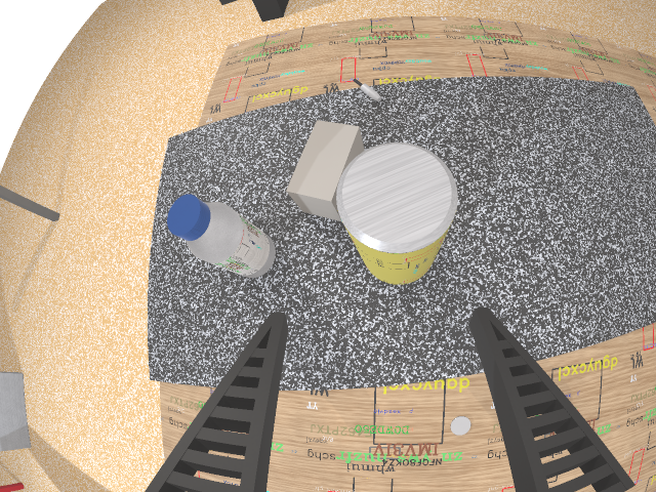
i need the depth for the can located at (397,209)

15.2cm

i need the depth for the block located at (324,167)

25.3cm

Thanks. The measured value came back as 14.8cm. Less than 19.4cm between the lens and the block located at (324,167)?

yes

